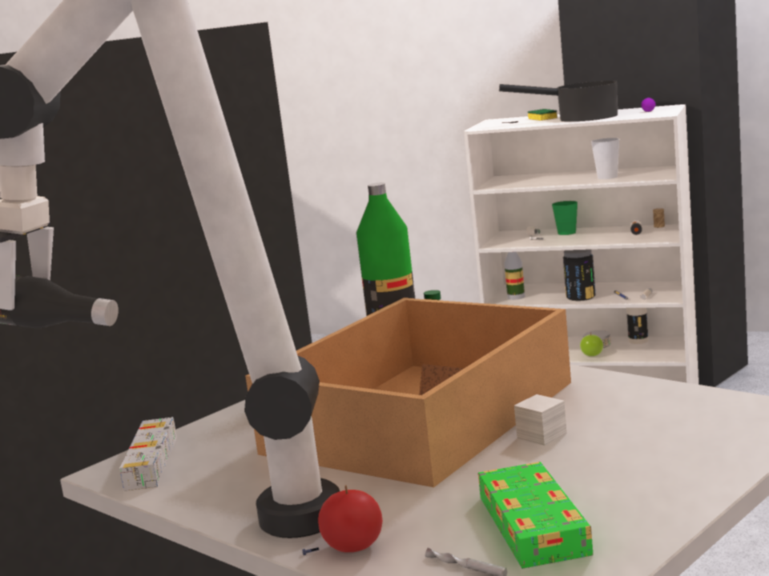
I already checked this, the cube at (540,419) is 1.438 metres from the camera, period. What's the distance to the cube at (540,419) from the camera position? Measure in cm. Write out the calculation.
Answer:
Distance: about 143.8 cm (as stated)
There's nothing to calculate: the depth is 143.8 cm.
